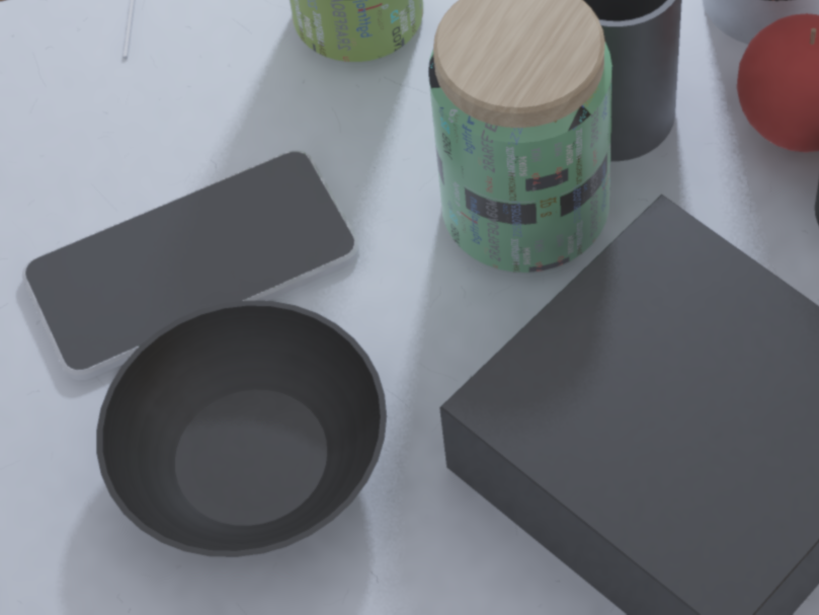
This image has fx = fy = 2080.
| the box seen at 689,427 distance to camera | 94.3 cm |
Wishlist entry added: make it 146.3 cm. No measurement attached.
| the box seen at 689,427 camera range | 94.3 cm |
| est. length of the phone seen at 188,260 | 15.8 cm |
